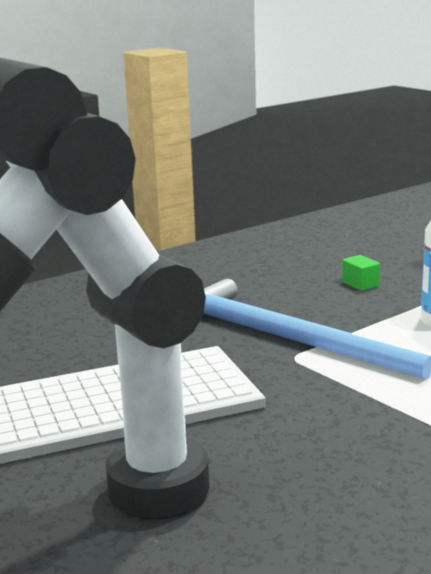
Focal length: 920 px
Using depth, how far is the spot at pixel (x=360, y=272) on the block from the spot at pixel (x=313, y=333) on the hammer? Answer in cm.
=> Looks like 19.4 cm.
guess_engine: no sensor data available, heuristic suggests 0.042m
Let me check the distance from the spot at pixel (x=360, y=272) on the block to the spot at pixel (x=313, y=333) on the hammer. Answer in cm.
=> About 19.4 cm.
